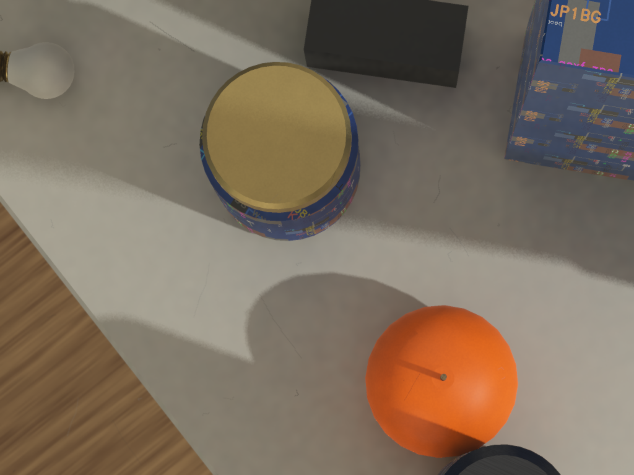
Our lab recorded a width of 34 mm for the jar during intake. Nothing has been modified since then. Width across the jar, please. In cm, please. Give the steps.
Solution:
Actual span ≈ 3.4 cm (your figure)
No estimate is needed, so the answer is 3.4 cm.
